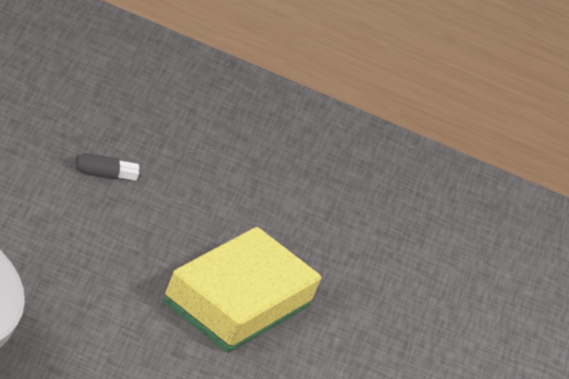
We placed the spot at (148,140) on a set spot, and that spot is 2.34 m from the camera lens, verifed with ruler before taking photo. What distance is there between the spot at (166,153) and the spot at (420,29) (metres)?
2.12 m

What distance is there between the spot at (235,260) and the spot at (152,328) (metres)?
0.09 m

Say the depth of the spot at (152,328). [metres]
2.15 m.

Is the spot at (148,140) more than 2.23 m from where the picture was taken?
Yes

